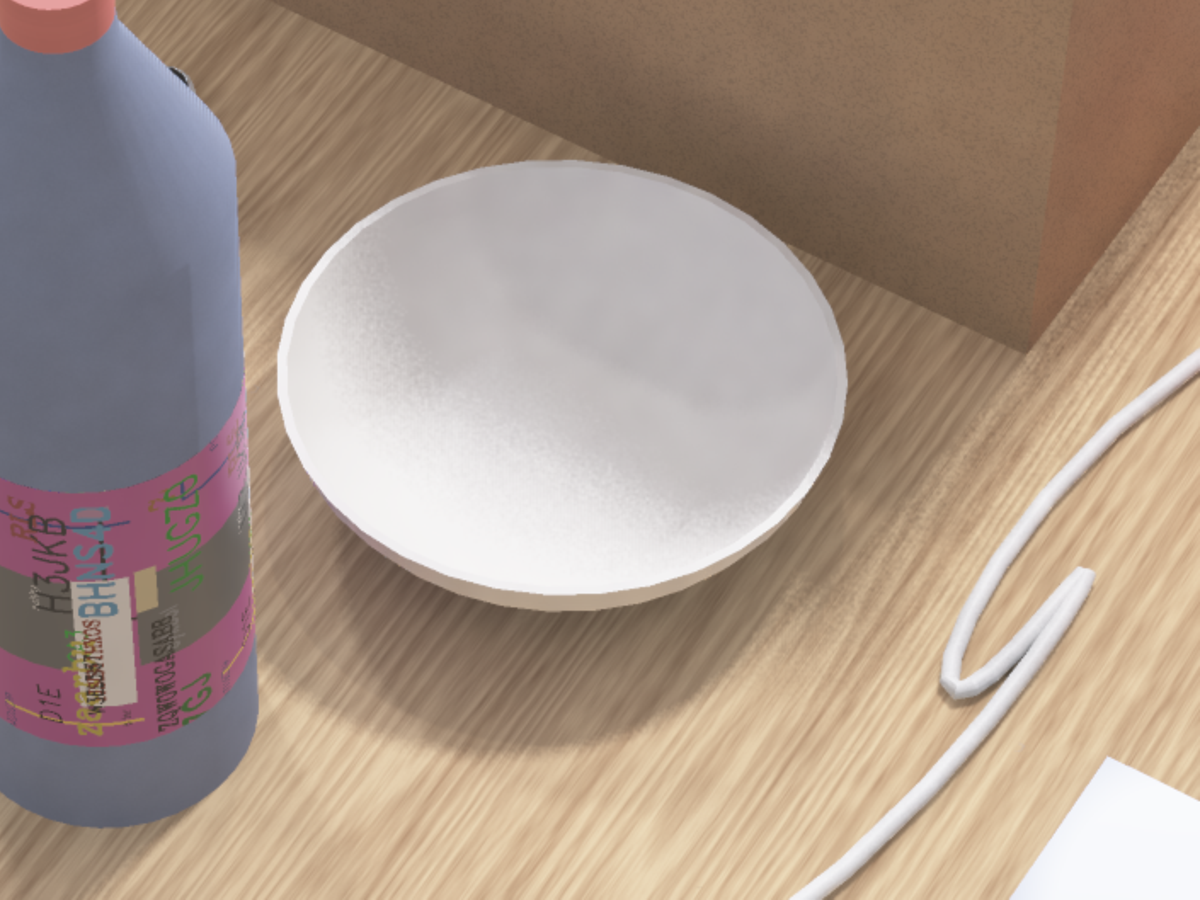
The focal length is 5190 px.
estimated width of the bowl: 0.17 m.
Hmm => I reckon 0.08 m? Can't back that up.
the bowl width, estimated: 0.17 m.
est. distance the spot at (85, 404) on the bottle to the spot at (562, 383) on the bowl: 0.28 m.
